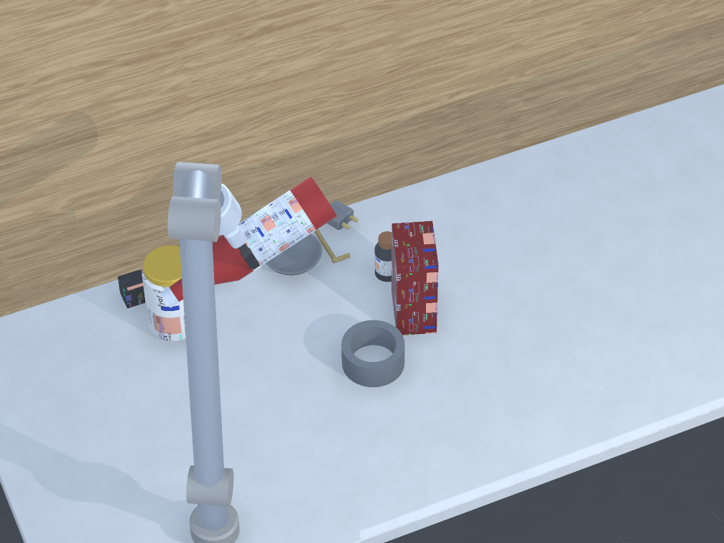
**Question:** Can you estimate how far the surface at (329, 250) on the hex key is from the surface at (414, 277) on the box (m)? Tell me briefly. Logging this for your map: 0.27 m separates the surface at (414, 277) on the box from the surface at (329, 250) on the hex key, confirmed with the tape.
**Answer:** The stated value is 0.27 m.

